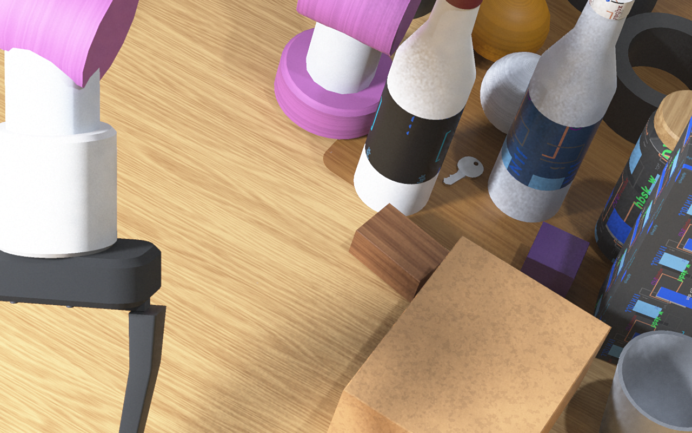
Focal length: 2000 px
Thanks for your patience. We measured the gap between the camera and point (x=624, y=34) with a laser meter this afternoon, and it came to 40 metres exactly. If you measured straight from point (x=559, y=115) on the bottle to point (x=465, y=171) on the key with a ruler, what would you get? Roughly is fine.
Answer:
0.13 metres
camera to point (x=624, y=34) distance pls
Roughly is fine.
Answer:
Roughly 1.62 metres. The 40 metres figure must have the wrong number or unit.
